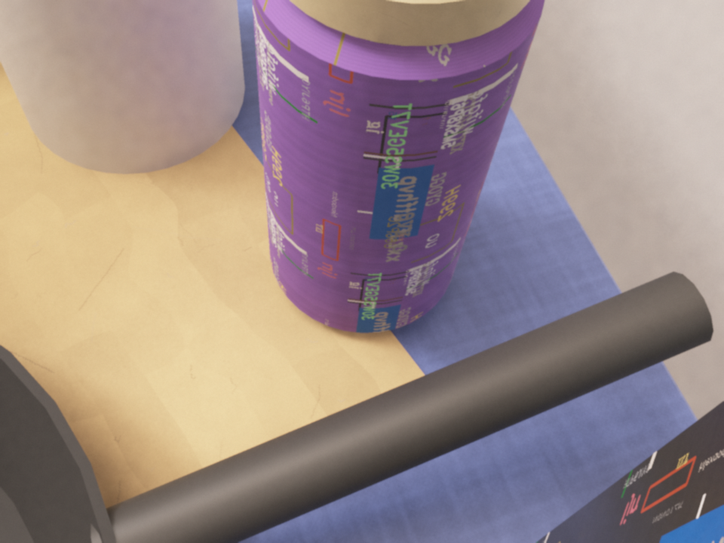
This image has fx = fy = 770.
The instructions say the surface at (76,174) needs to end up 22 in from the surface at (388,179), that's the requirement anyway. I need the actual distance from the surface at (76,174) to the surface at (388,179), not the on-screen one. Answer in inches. ~6.4 in.
